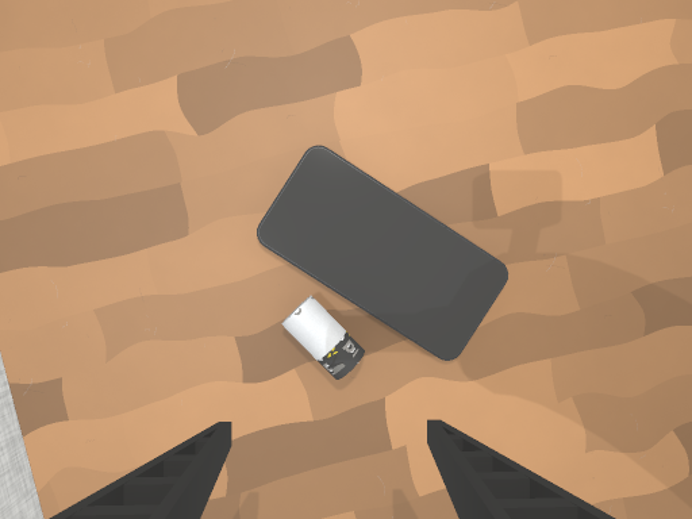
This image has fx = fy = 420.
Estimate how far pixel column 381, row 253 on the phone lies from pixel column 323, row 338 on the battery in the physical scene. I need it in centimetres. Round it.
My estimate is 7 cm.

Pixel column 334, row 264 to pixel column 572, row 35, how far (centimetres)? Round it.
About 22 cm apart.

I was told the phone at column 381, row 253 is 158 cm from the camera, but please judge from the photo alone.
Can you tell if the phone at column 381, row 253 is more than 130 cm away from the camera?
no

